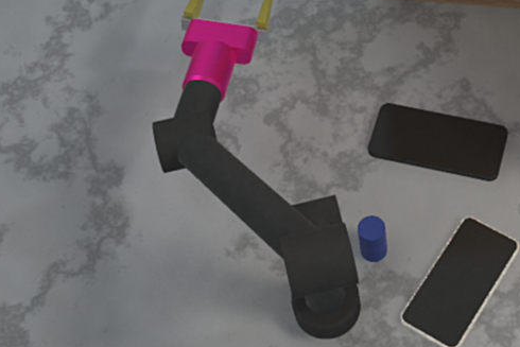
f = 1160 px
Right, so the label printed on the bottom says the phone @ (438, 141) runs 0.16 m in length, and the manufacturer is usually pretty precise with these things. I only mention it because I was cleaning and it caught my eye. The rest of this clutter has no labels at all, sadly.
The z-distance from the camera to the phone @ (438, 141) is 1.41 m.
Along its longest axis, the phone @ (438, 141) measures 0.16 m.
